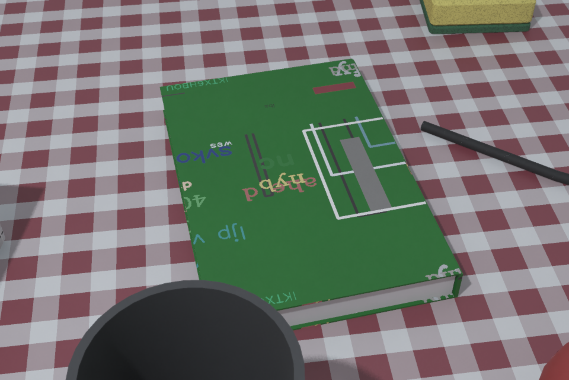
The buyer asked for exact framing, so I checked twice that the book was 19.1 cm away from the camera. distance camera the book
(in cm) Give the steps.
Distance: about 19.1 cm (your figure)
There's nothing to calculate: the depth is 19.1 cm.
